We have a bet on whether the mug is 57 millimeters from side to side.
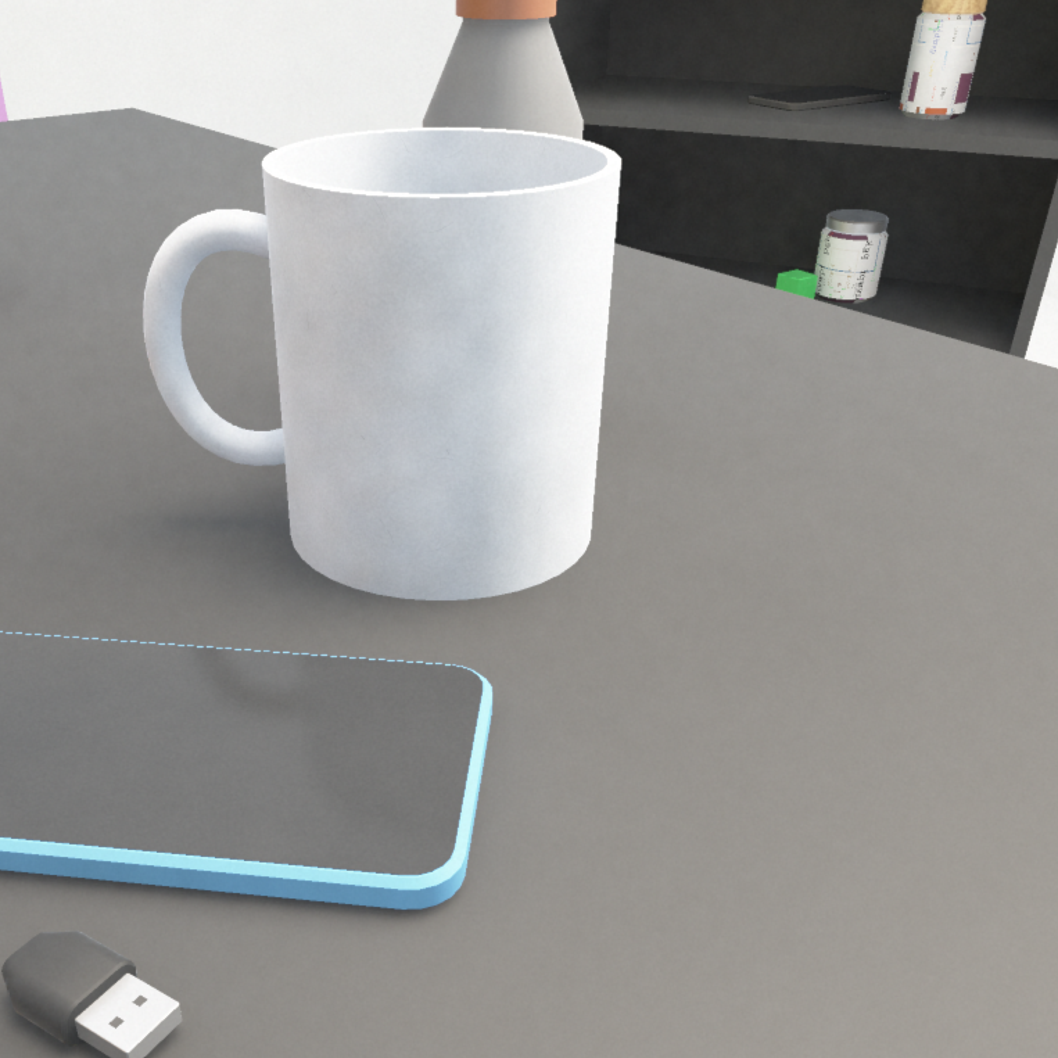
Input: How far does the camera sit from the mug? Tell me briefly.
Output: Relative to the camera, the mug sits at a depth of 277 millimeters.
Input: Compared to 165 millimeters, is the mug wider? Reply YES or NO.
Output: NO.
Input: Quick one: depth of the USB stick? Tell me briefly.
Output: The USB stick sits 191 millimeters from the camera.
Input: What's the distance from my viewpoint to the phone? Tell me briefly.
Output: The phone sits 243 millimeters from the camera.
